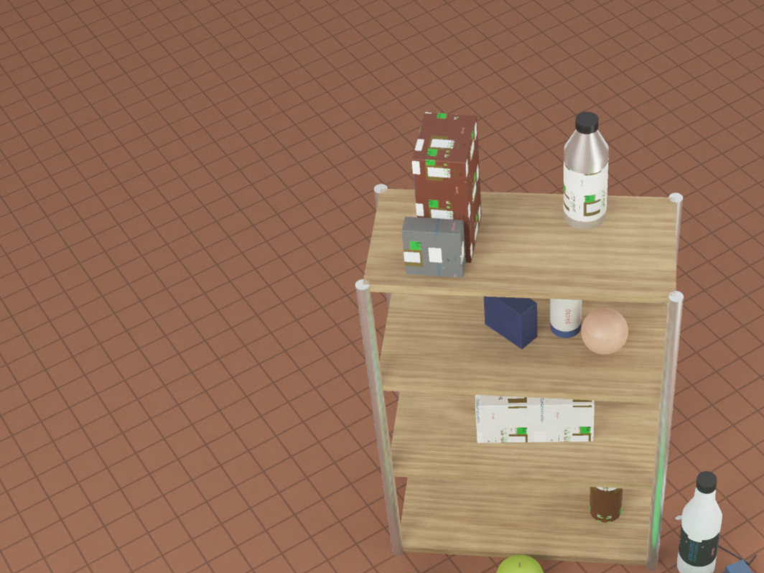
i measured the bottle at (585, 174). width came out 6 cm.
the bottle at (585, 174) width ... 6 cm.
